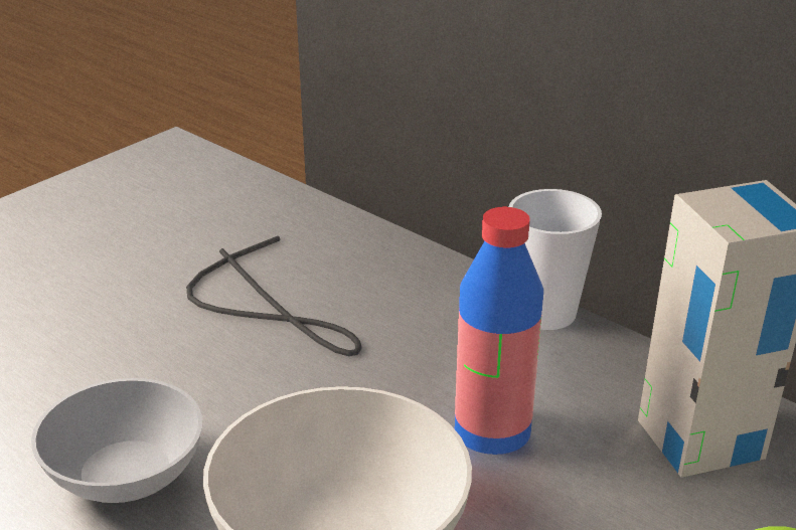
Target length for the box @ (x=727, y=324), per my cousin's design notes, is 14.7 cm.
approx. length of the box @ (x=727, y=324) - 19.9 cm
